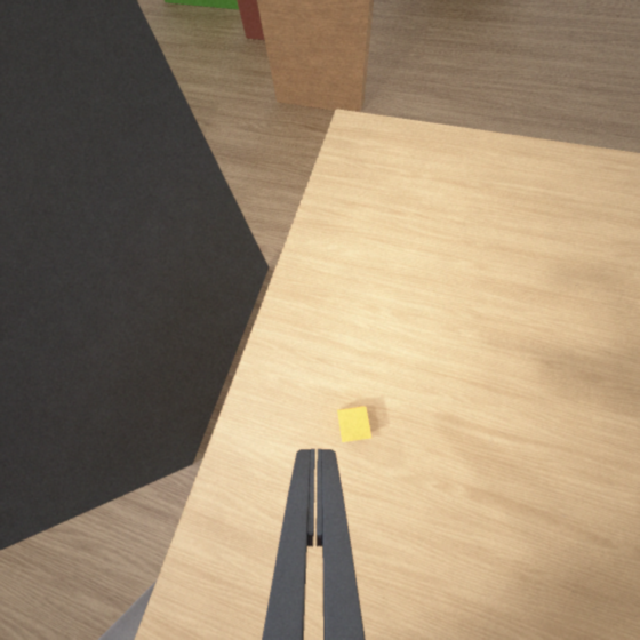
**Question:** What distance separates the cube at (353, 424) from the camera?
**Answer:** 28.9 cm

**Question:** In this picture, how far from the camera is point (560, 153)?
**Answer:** 42.6 cm

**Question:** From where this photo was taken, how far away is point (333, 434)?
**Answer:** 31.8 cm

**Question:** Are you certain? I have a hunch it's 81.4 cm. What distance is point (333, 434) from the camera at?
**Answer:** 31.8 cm

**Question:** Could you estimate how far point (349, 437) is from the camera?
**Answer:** 28.6 cm

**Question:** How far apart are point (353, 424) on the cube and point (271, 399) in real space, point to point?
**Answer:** 11.1 cm

